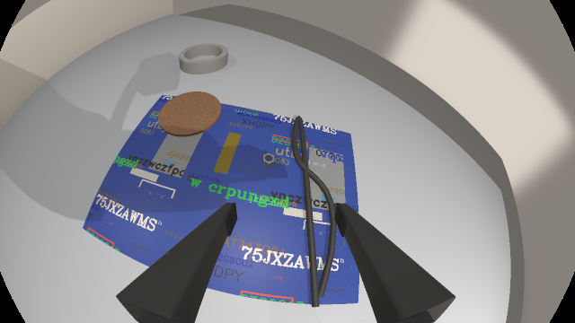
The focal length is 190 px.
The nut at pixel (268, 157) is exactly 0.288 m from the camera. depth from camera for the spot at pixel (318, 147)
0.325 m
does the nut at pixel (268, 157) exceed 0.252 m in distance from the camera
yes
